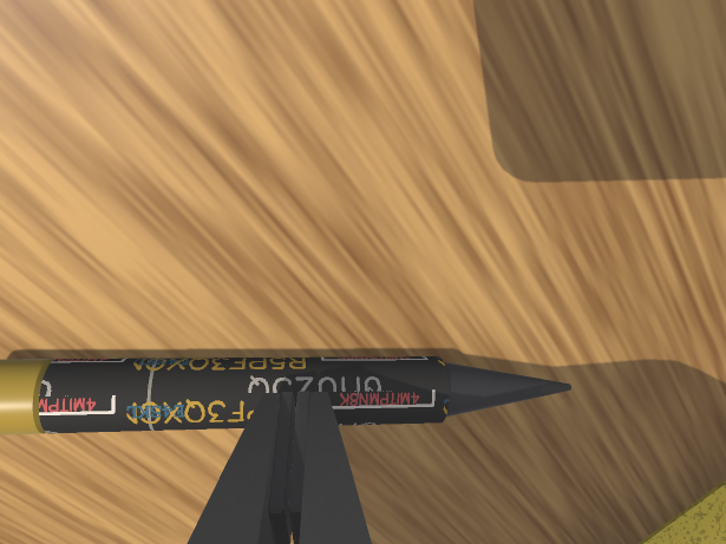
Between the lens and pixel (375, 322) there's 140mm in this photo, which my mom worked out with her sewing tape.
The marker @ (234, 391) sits 126mm from the camera.
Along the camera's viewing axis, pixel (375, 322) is 140mm out.
